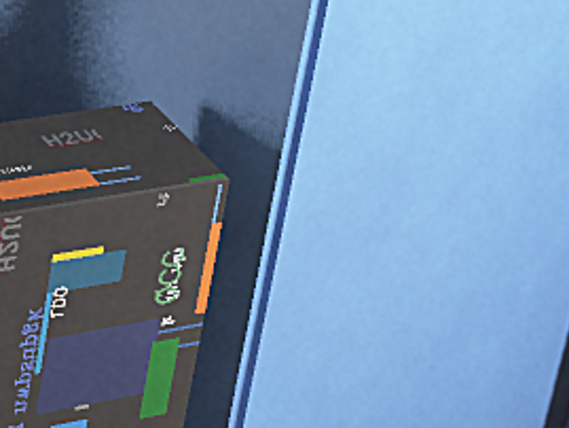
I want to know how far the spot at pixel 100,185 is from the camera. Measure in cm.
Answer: It's 107.3 cm away.
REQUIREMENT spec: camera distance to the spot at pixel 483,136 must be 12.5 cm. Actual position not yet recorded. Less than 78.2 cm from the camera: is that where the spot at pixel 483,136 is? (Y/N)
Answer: N.
